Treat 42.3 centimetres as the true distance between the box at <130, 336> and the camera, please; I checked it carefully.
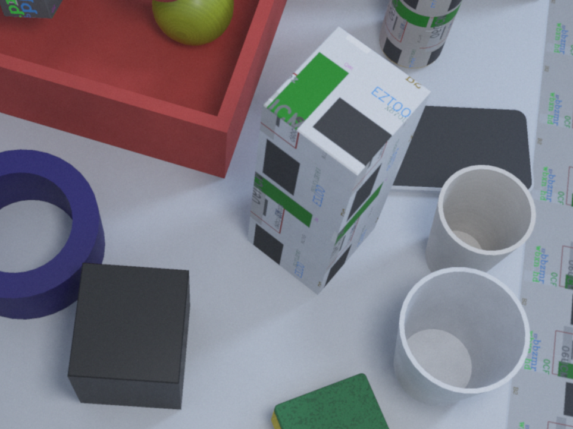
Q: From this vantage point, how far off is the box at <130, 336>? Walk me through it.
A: Distance from the camera ≈ 42.3 cm (from the question)
So the depth is 42.3 cm.
